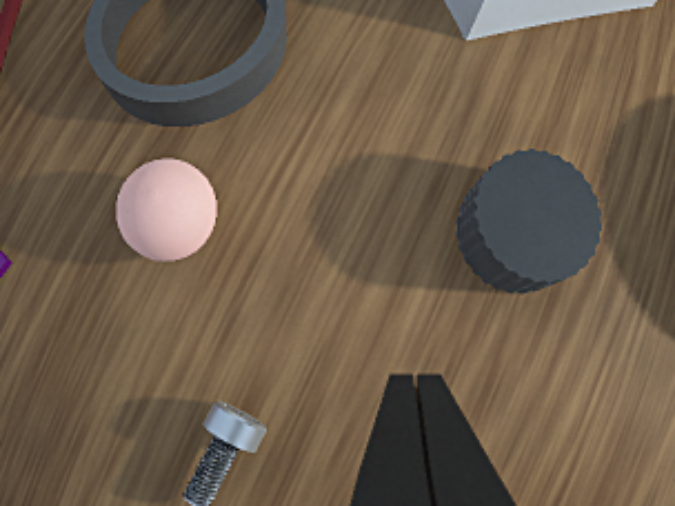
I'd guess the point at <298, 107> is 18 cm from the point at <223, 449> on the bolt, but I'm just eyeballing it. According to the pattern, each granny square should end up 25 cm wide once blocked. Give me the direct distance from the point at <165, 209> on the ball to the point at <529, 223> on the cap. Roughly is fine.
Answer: ~14 cm
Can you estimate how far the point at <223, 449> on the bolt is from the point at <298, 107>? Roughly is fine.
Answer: Approximately 15 cm.
